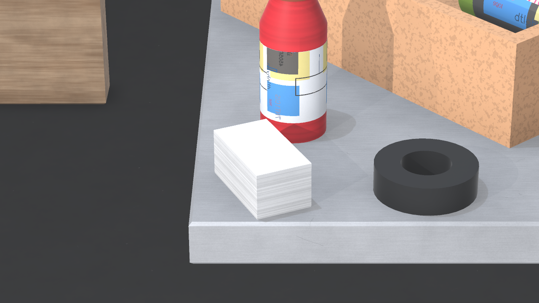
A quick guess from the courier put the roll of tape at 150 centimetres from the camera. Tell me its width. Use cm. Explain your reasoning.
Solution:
Depth: about 105.5 cm
Edges: (373, 174), (478, 179)
Apparent span = sqrt((478 - 373)^2 + (179 - 174)^2) = 105 px
Focal length: about 1710 px
Real span = depth * apparent span / focal length = 105.5 * 105 / 1710 = 6.5 cm
